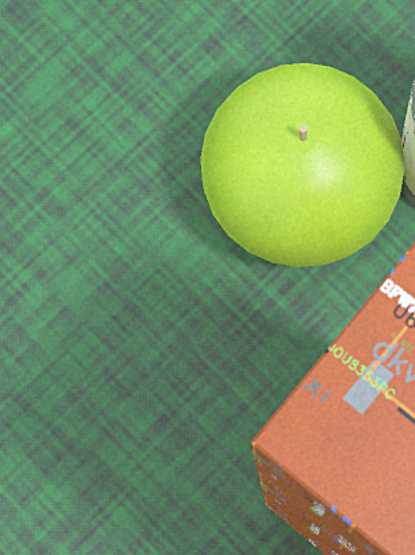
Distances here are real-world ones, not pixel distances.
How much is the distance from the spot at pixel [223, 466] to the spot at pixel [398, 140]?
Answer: about 13.2 cm
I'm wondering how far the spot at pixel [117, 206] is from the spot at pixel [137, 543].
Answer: about 12.4 cm
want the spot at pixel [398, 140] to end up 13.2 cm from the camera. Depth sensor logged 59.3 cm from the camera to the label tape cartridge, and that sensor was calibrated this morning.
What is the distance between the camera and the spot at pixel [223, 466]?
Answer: about 57.6 cm
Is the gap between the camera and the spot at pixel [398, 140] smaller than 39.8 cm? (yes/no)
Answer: no
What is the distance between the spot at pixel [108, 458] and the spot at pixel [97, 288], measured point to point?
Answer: about 6.3 cm
